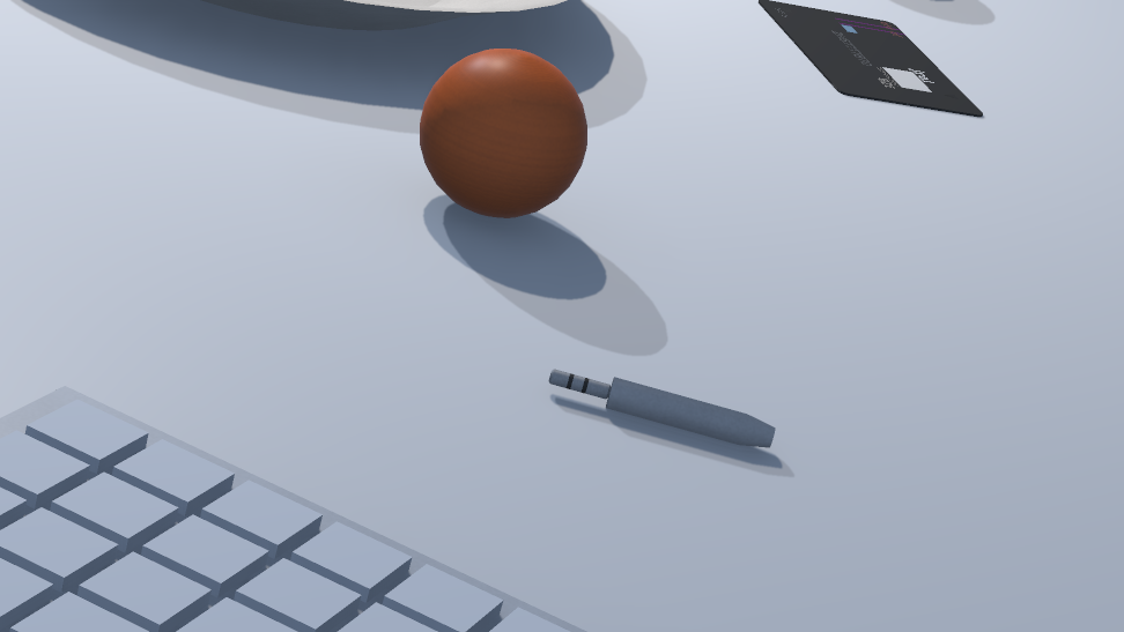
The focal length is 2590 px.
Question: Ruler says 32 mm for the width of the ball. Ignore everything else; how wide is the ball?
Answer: 32 mm

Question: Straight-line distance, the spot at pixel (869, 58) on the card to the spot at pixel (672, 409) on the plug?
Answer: 256 mm

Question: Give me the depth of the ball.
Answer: 491 mm

